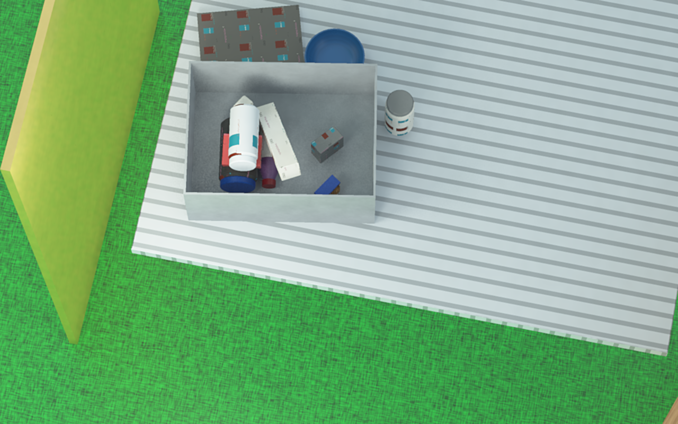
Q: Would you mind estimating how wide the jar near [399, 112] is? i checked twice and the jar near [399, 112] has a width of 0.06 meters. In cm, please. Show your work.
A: Actual span = 6.0 cm (given)
So the width is 6.0 cm.
